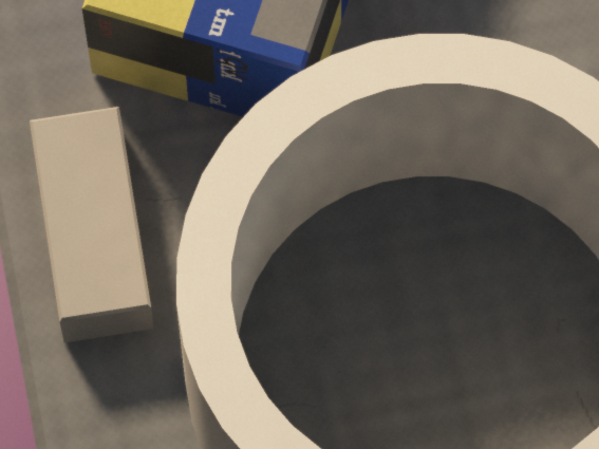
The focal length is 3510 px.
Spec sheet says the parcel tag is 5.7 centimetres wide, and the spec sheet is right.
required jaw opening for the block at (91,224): 1.7 centimetres
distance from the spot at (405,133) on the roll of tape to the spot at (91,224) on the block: 6.2 centimetres
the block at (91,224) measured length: 4.3 centimetres
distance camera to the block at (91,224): 66.5 centimetres
